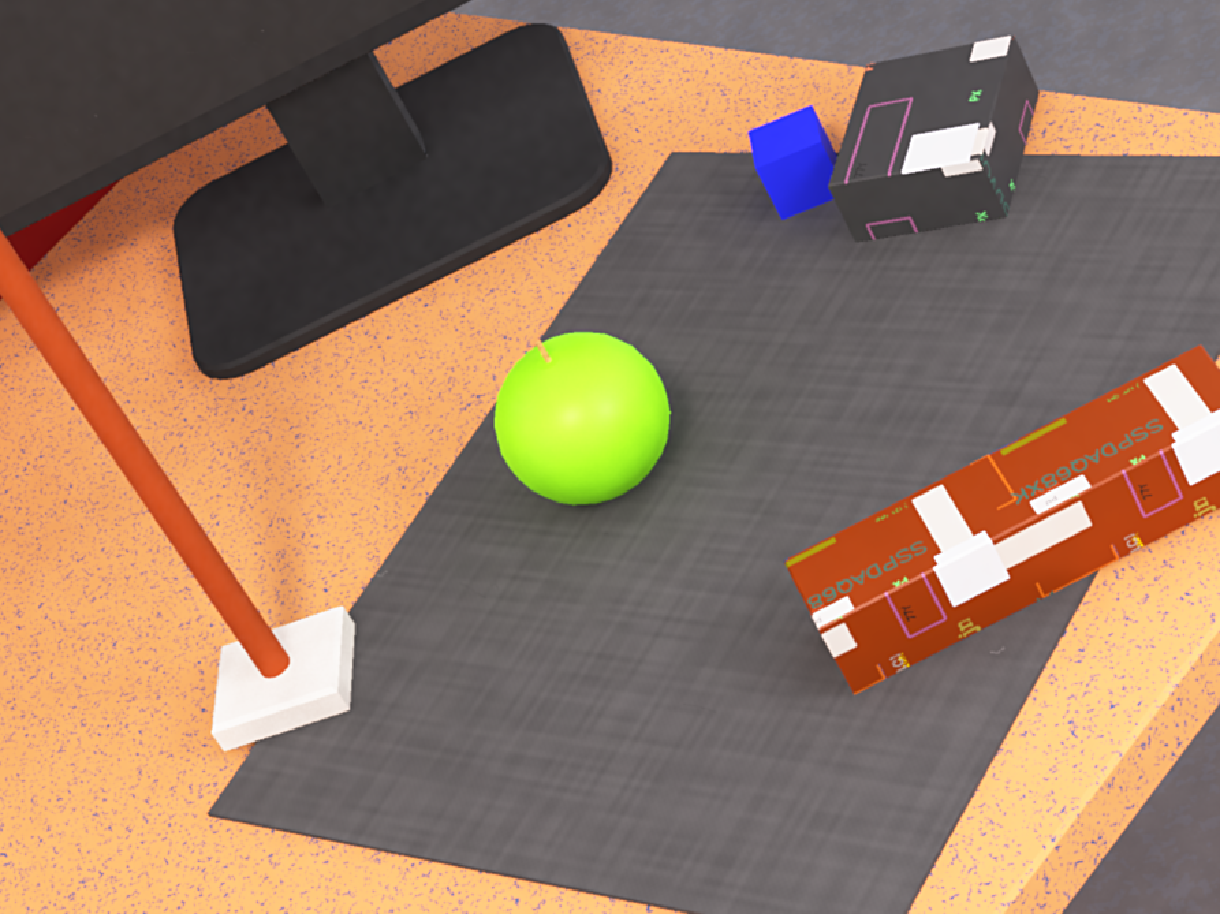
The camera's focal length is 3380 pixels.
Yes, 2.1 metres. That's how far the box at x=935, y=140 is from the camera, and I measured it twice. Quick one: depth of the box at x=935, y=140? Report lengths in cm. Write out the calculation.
Depth ~ 210.0 cm (as stated)
No estimate is needed, so the answer is 210.0 cm.
